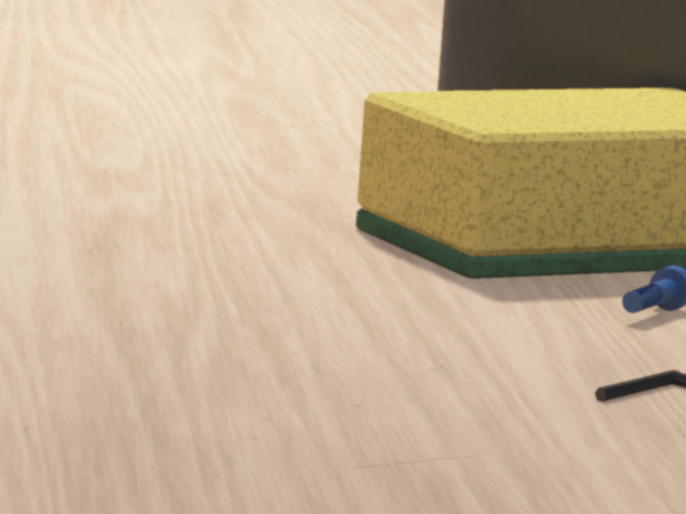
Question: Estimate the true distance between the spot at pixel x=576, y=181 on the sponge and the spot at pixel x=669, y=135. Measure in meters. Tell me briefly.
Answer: About 0.031 metres apart.

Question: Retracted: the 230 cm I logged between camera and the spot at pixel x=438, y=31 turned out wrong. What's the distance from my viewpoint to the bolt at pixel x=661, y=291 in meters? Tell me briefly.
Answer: Roughly 0.893 metres.

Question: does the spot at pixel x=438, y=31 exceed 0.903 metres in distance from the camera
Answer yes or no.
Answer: Yes.

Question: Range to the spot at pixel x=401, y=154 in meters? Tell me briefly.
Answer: About 0.956 metres.

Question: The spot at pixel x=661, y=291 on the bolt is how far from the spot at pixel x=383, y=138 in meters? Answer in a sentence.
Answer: It comes to 0.109 metres.

